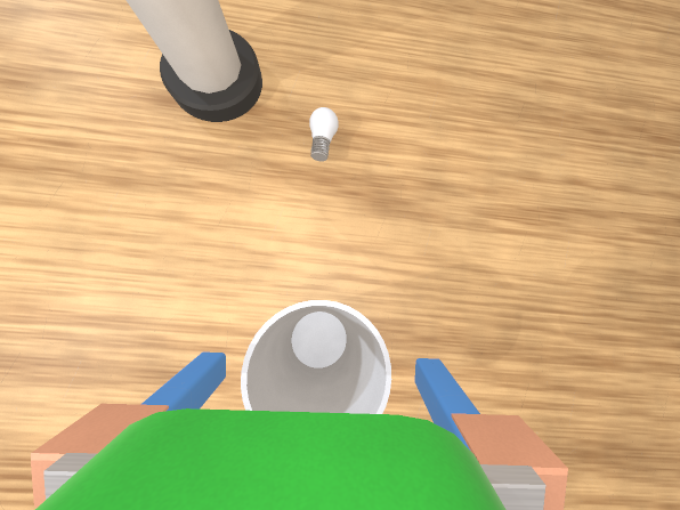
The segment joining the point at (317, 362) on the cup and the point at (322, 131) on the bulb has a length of 21 centimeters.
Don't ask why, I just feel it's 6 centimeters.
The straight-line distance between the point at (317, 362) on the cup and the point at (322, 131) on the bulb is 21 centimeters.
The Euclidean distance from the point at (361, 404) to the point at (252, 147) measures 24.2 centimeters.
